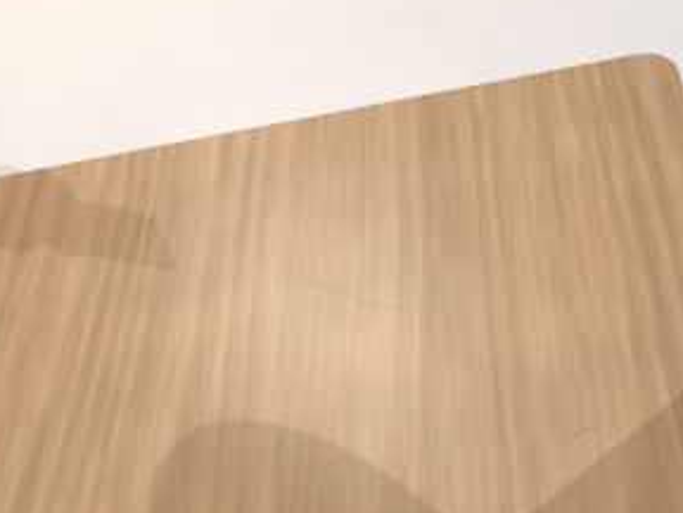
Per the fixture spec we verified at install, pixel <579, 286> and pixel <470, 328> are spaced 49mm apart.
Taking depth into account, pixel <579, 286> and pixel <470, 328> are 49mm apart.
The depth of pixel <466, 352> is 379mm.
